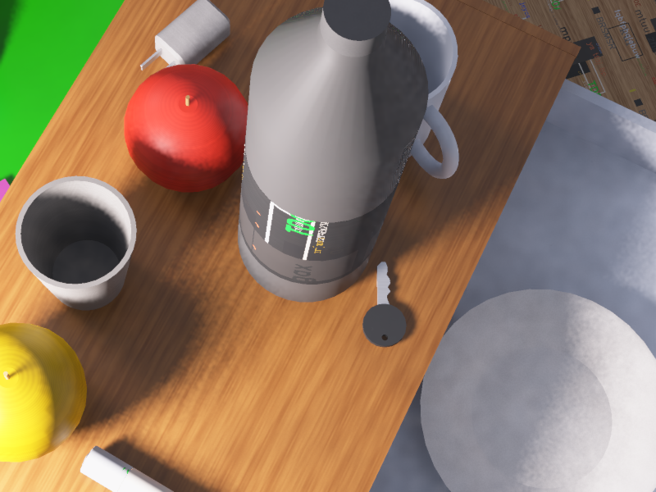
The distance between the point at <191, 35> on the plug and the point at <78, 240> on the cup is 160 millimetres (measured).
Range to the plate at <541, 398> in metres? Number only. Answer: 0.981
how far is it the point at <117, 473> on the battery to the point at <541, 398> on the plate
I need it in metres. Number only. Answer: 0.315
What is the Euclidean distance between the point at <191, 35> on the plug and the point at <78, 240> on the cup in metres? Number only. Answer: 0.16
